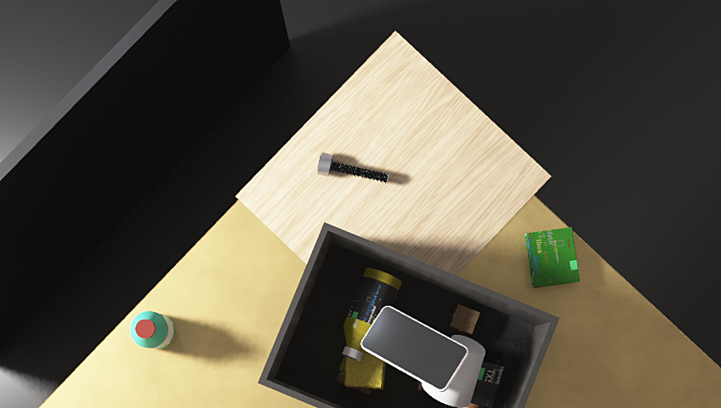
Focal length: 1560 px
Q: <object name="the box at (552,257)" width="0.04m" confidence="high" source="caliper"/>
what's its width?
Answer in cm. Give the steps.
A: True span = 4.0 cm, as given
Answer: 4.0 cm
